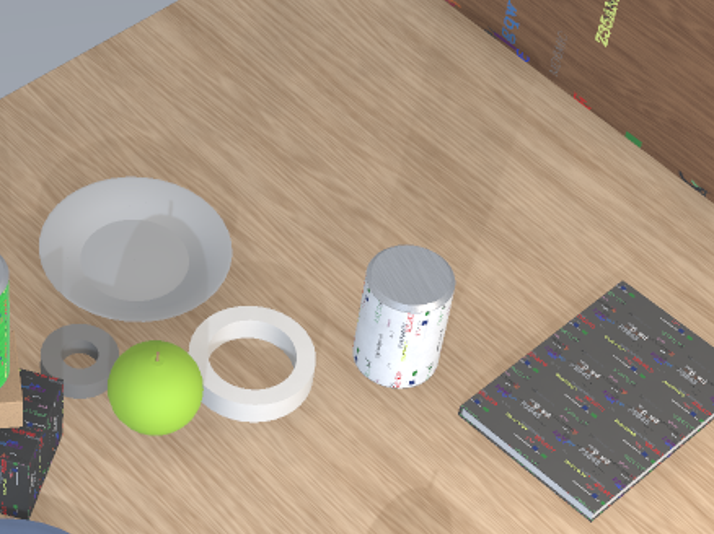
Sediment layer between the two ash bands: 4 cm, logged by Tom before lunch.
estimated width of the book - 15 cm
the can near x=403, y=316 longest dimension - 12 cm
